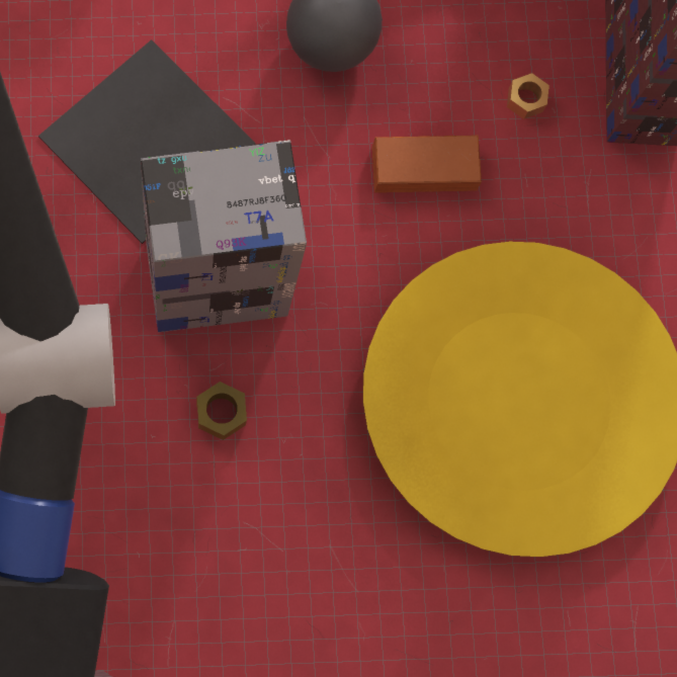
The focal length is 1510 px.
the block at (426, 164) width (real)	4 centimetres
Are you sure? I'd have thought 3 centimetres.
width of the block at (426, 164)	4 centimetres
